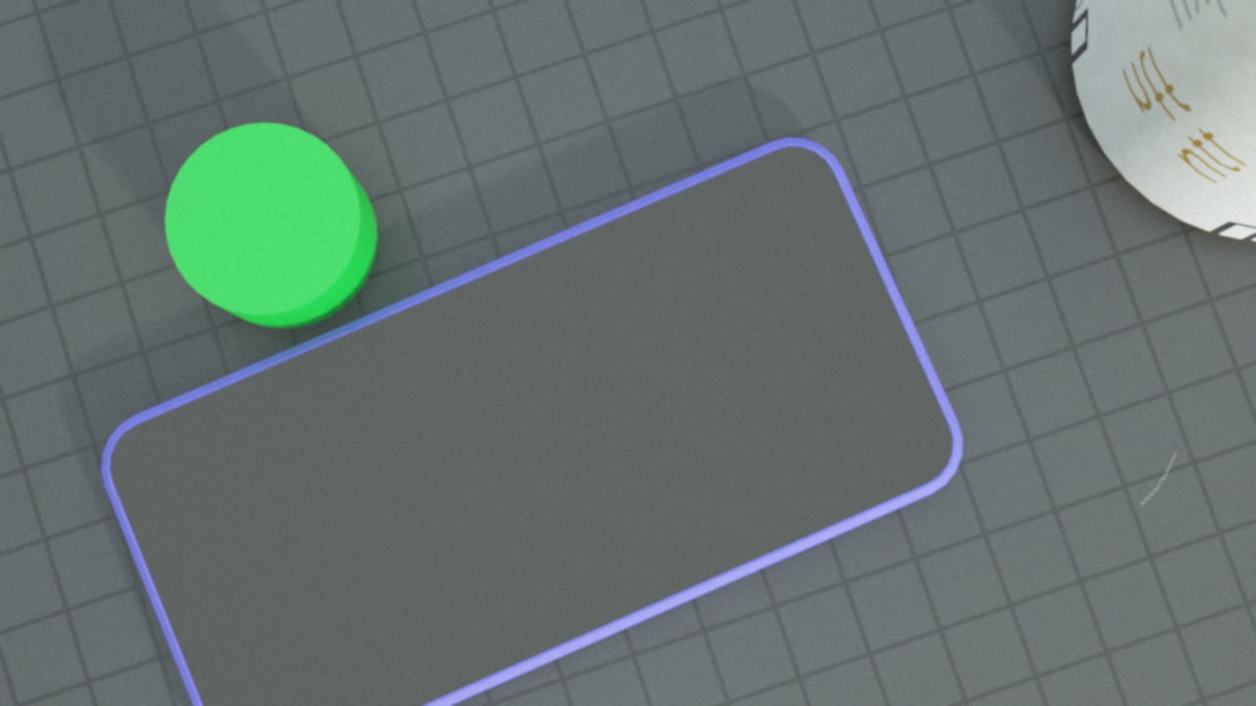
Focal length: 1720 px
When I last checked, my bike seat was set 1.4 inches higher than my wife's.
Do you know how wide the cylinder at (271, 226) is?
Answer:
1.5 inches
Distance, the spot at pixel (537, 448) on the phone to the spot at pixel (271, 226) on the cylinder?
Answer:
2.5 inches
